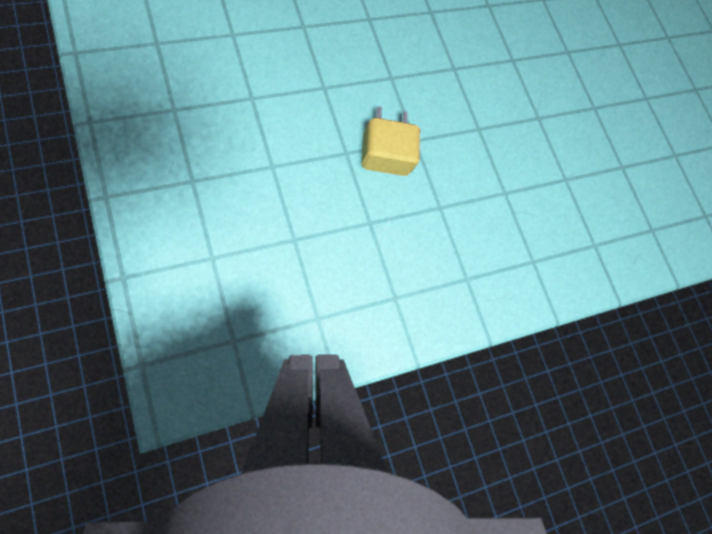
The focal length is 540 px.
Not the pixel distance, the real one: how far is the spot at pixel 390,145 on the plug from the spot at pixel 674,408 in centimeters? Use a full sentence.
A string stretched from the spot at pixel 390,145 on the plug to the spot at pixel 674,408 would measure 114.9 centimeters.
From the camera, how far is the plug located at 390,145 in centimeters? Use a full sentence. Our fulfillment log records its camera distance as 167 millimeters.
The depth at the plug located at 390,145 is 16.7 centimeters.
